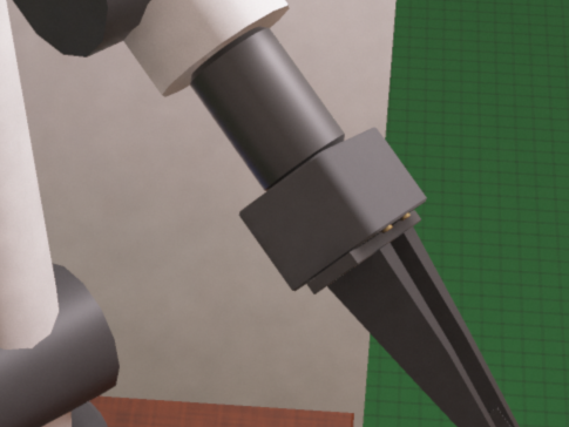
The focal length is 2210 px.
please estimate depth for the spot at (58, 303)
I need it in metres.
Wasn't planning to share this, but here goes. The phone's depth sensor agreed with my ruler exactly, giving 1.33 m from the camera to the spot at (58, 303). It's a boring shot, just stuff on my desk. 1.33 m
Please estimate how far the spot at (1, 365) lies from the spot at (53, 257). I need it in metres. 0.33 m
